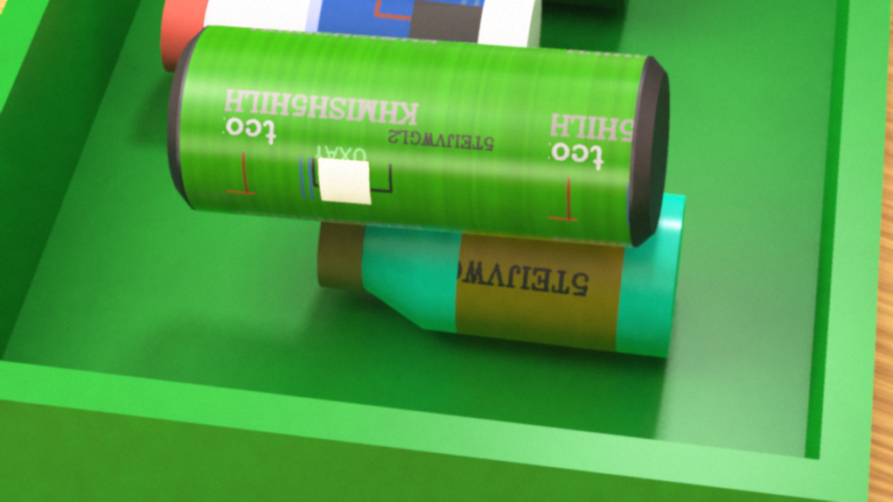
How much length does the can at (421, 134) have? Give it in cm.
approximately 13.7 cm
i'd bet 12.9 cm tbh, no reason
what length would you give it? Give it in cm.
approximately 13.7 cm
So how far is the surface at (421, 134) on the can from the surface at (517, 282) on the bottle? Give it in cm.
approximately 6.3 cm
